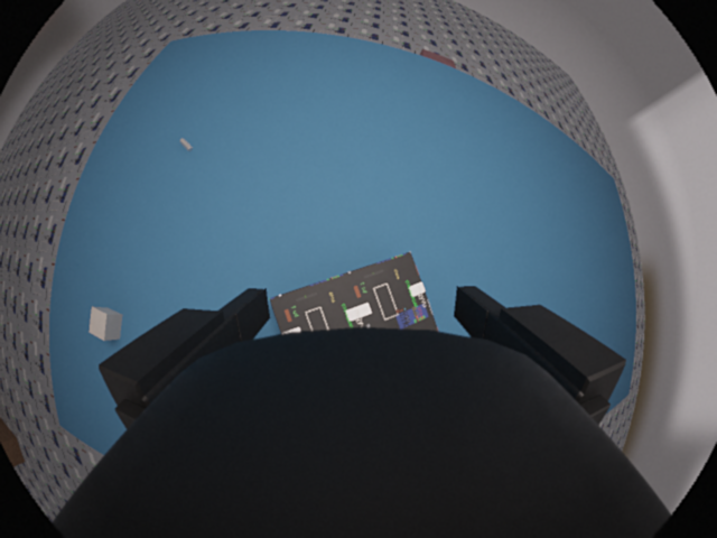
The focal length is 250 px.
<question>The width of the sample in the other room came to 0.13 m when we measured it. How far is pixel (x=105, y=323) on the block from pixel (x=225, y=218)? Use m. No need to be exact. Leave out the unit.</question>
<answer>0.21</answer>
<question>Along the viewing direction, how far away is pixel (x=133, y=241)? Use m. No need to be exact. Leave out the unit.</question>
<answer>0.23</answer>
